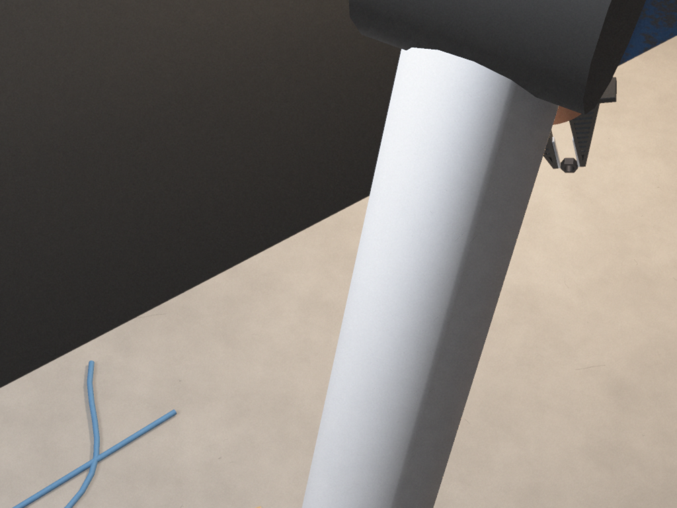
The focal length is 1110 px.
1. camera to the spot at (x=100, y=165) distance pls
Approximately 133.8 centimeters
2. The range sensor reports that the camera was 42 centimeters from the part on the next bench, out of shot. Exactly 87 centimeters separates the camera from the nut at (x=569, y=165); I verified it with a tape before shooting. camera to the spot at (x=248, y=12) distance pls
Approximately 123 centimeters
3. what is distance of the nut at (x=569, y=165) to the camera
87 centimeters
